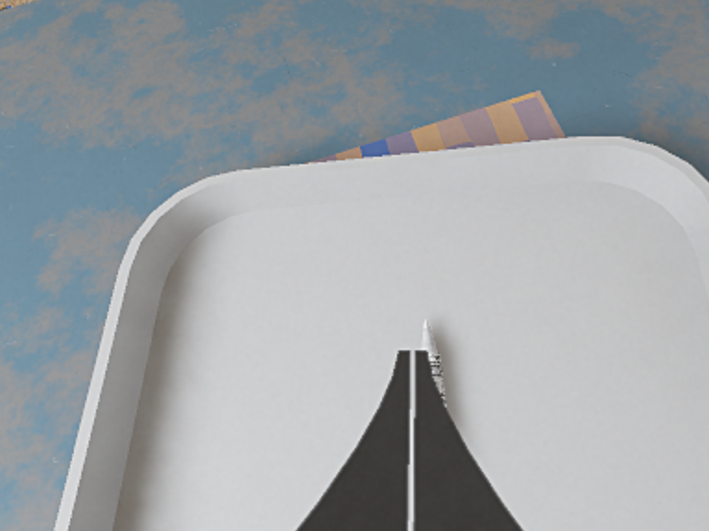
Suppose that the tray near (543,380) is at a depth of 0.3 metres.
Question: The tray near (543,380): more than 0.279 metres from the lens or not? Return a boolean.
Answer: true

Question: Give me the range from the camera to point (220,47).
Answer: 0.516 metres

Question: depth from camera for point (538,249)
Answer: 0.342 metres

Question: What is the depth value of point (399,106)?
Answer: 0.436 metres

